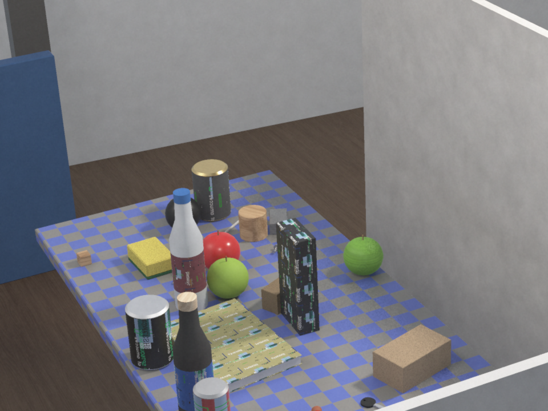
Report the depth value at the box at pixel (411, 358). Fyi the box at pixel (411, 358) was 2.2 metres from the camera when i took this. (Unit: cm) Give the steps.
Depth ≈ 220.0 cm (given)
So the depth is 220.0 cm.
